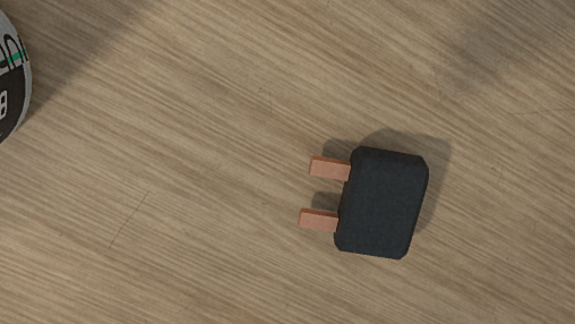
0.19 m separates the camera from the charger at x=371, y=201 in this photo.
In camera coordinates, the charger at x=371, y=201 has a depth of 0.19 m.
